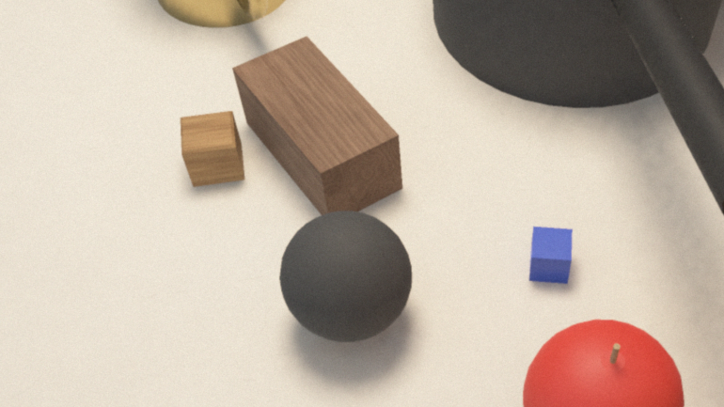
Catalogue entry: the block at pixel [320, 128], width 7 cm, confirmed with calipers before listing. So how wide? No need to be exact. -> 7 cm
